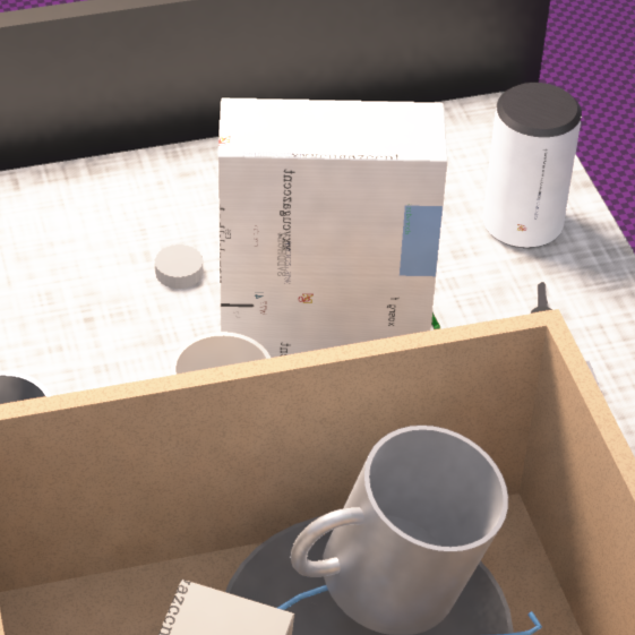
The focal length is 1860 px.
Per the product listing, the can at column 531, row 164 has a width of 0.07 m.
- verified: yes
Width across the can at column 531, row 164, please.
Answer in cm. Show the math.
Real size = 7.0 cm (your figure)
So the width is 7.0 cm.
